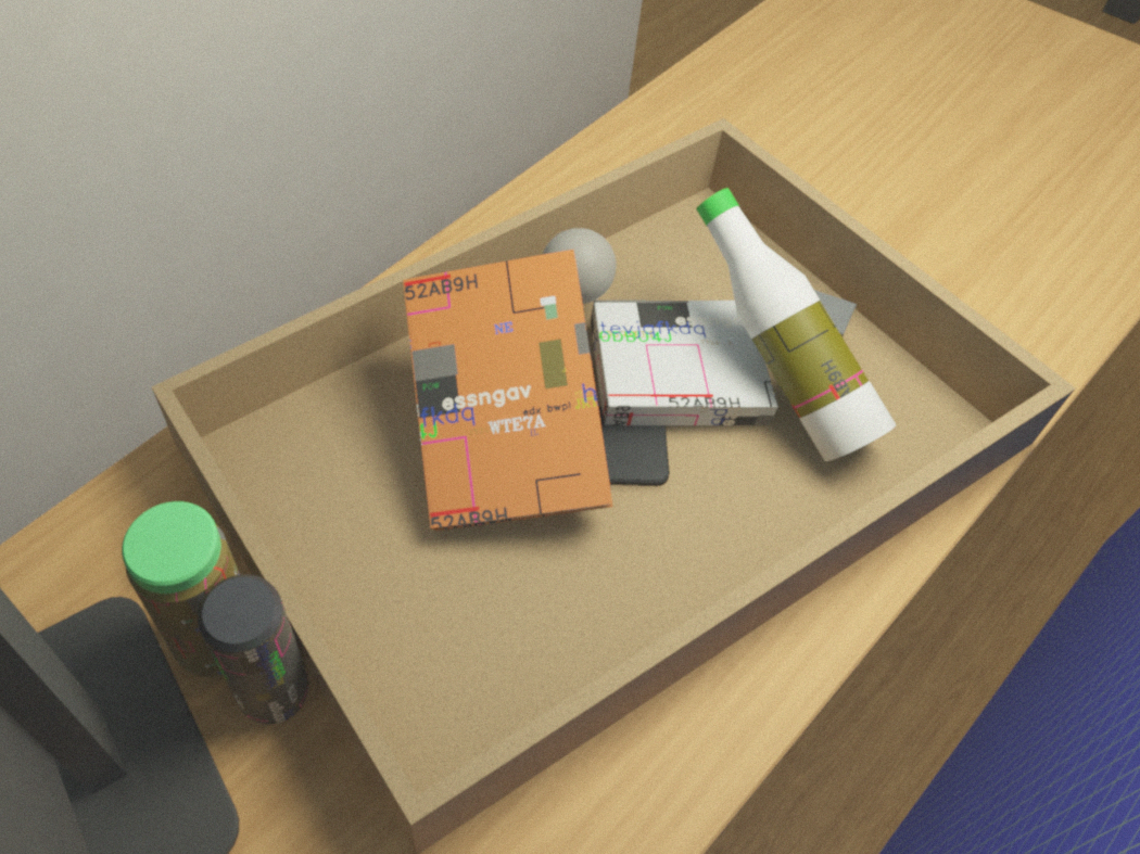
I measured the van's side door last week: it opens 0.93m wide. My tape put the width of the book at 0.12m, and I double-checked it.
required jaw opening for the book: 0.12m
